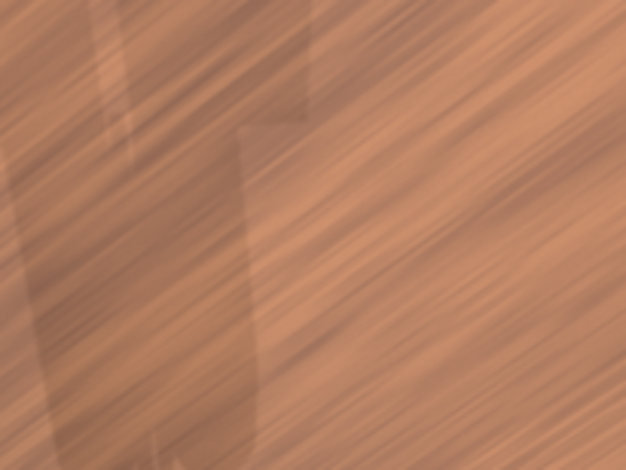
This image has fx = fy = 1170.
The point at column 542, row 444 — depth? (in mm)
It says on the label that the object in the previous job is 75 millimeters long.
178 millimeters
